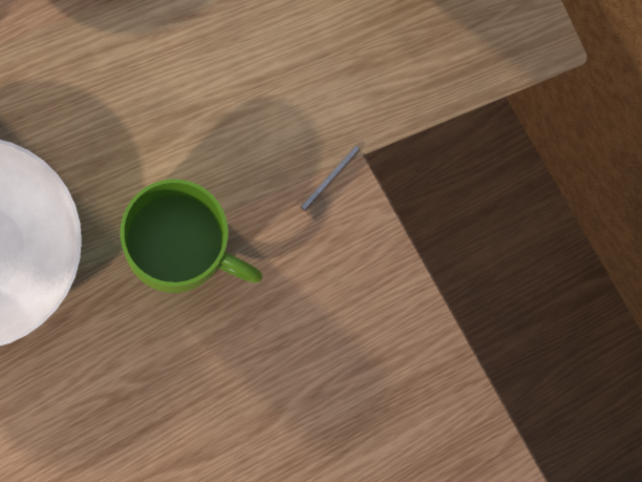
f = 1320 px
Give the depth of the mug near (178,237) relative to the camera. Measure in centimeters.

Around 110.4 cm.

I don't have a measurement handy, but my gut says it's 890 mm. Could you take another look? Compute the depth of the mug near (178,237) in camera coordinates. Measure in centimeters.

I'd estimate 110.4 cm.

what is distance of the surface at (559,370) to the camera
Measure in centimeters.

Estimated at 181.6 cm.

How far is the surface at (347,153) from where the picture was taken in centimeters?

I'd estimate 112.8 cm.

